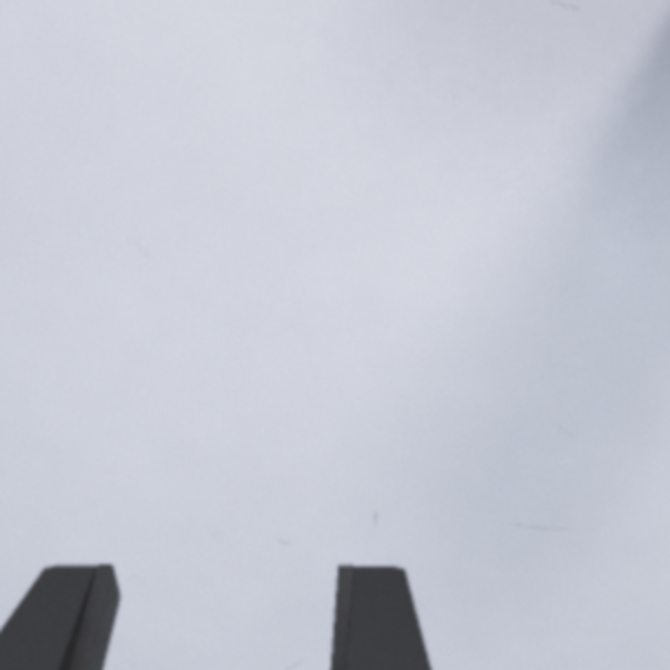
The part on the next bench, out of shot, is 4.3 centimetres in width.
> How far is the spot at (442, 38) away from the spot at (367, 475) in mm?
138 millimeters
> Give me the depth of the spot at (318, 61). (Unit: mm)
275 millimeters
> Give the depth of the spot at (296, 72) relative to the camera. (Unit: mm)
277 millimeters
